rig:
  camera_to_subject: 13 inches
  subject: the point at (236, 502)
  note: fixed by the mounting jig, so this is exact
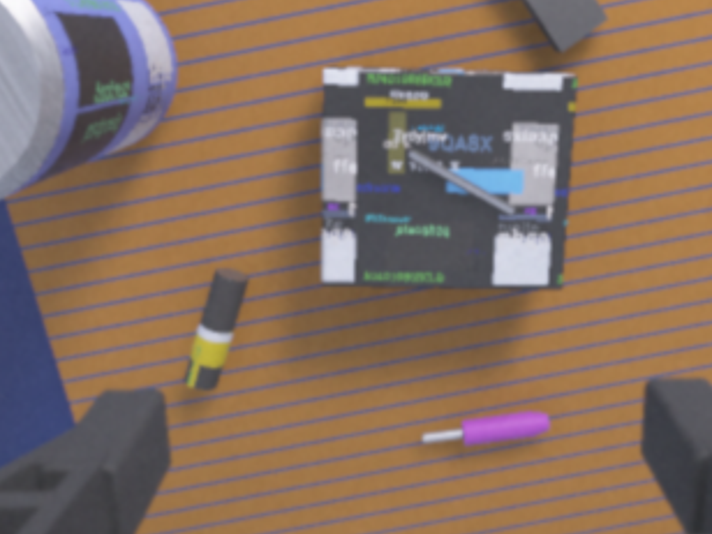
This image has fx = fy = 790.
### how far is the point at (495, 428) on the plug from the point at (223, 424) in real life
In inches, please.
I get 4.2 inches.

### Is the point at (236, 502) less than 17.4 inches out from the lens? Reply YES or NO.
YES

